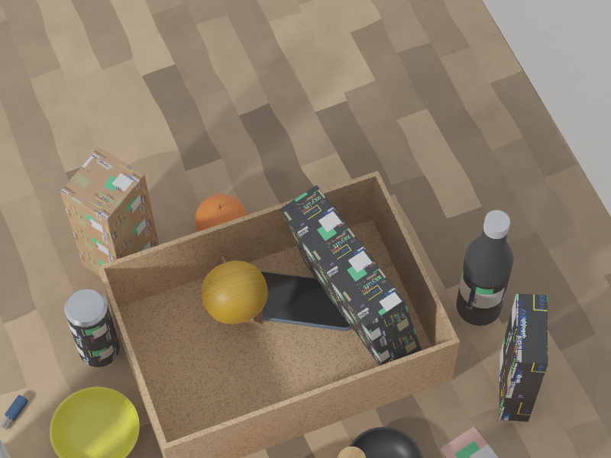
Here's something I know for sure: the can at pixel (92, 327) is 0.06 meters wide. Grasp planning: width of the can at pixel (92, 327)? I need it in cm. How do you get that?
Physical size = 6.0 cm, as given
There's nothing to calculate: the width is 6.0 cm.
